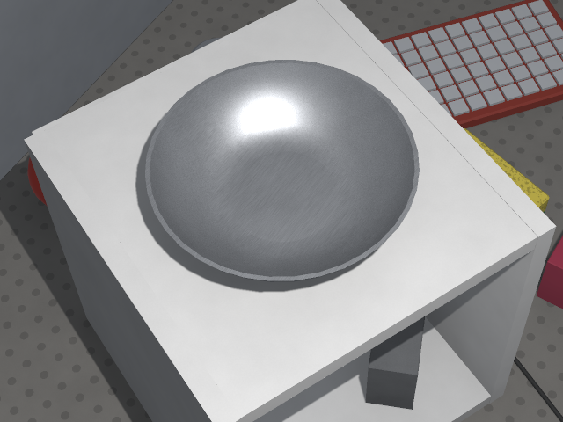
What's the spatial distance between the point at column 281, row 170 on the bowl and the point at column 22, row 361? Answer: 355 mm
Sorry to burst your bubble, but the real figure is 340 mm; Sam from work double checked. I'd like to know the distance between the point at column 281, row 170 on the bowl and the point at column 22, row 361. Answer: 340 mm
